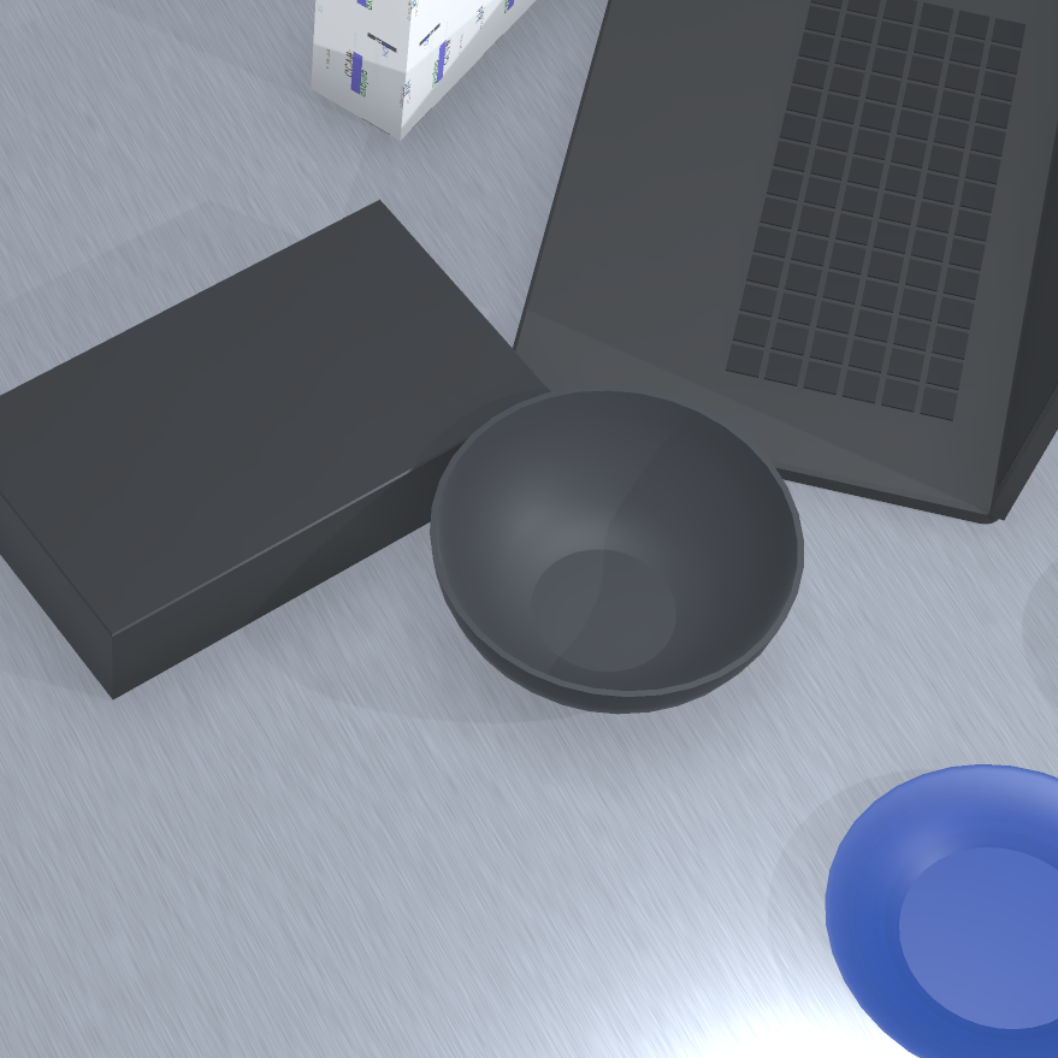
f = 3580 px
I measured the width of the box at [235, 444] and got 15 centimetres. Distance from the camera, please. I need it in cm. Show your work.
True size ≈ 15.0 cm (as stated)
Endpoints: (175, 306), (327, 577)
Apparent size = √((327 - 175)² + (577 - 306)²) = 311 px
Depth = focal length × true size / apparent size = 3580 × 15.0 / 311 = 172.7 cm
